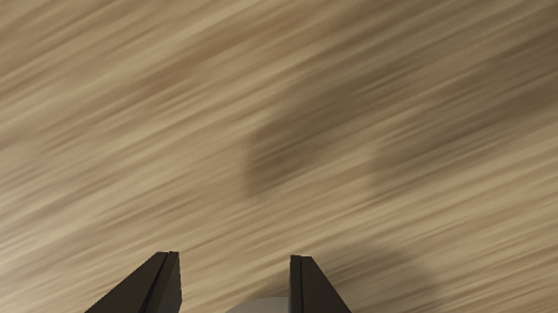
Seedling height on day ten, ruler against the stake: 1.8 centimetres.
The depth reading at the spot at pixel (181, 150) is 11.5 centimetres.
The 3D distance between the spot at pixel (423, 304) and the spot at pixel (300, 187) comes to 5.2 centimetres.
